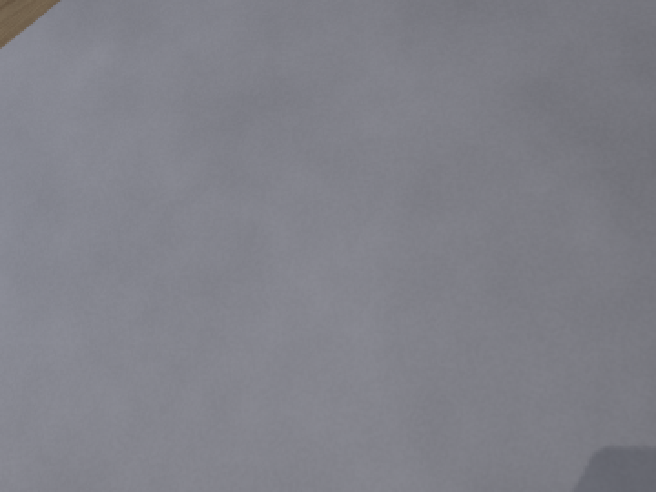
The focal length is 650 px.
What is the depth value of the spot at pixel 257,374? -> ~13.5 cm.
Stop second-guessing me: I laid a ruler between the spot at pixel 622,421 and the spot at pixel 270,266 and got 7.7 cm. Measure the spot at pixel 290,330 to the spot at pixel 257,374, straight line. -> ~1.1 cm.
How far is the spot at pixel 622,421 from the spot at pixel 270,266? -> 7.7 cm.
